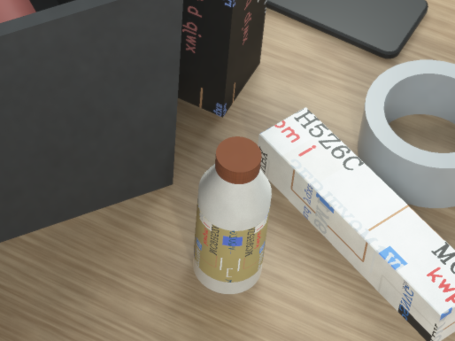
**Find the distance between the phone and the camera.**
roughly 132 cm

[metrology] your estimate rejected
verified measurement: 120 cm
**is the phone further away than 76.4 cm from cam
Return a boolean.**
true

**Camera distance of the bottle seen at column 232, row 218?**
roughly 97.9 cm

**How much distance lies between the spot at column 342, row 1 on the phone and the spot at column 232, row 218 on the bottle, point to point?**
roughly 28.1 cm

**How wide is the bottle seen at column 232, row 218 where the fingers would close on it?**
roughly 4.4 cm

